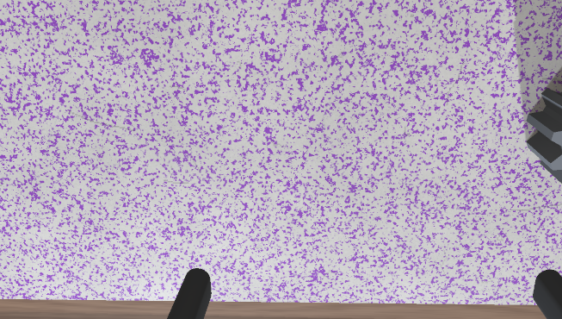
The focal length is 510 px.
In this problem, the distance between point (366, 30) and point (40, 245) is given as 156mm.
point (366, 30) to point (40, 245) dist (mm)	156
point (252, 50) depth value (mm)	179
